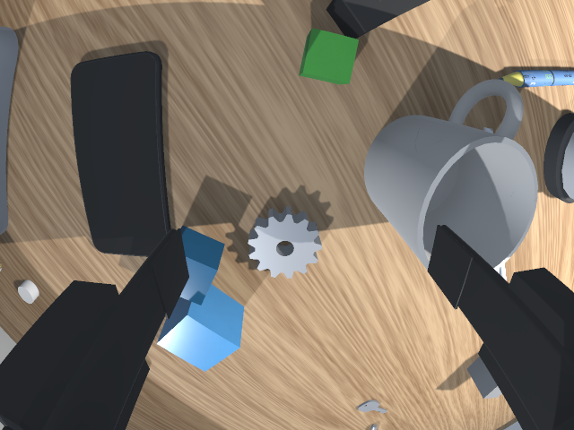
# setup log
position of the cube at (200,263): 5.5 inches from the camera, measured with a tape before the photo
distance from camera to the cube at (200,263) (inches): 5.5
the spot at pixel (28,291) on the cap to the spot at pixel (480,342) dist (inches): 16.2
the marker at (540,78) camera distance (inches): 4.7
